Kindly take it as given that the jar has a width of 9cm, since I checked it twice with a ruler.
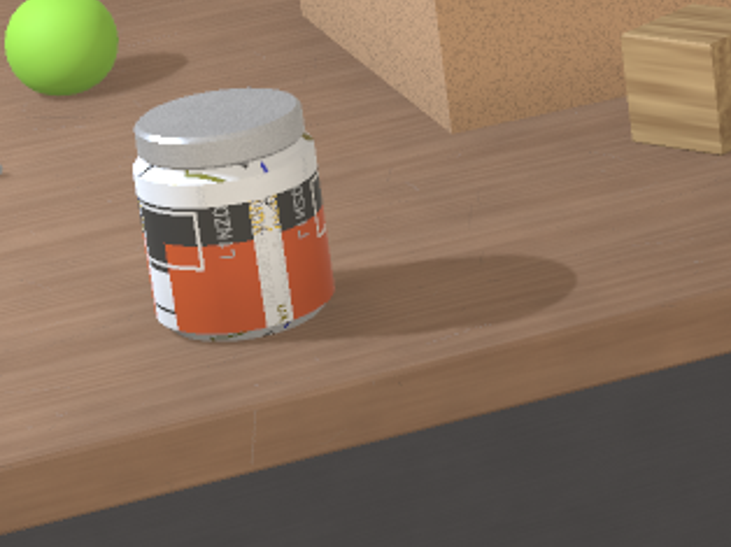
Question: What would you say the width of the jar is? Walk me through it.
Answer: True span = 9.0 cm, as given
No estimate is needed, so the answer is 9.0 cm.
